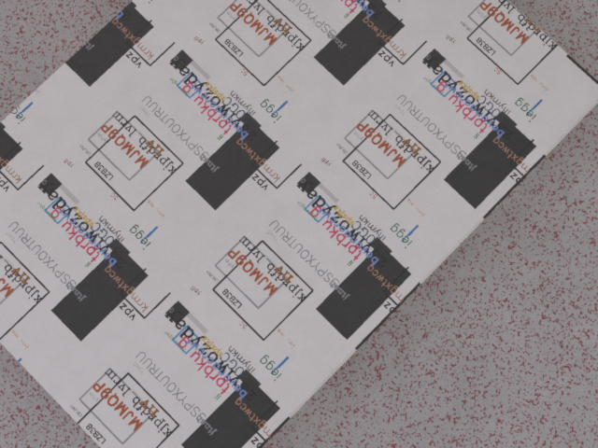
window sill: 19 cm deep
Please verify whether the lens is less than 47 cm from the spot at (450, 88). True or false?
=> true
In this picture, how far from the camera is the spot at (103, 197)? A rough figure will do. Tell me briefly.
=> Its depth is about 39 cm.
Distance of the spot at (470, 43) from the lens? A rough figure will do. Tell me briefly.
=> It's 40 cm away.
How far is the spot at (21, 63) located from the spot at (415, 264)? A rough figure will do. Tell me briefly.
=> My estimate is 18 cm.
